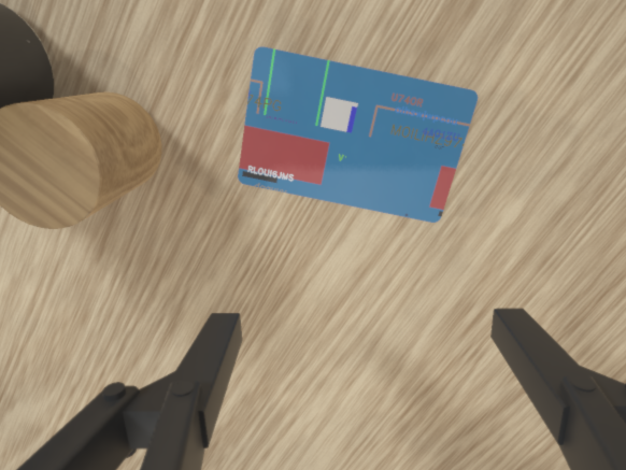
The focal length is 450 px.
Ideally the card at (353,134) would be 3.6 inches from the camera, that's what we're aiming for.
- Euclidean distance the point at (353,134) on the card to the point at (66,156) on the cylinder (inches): 3.9
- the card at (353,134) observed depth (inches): 7
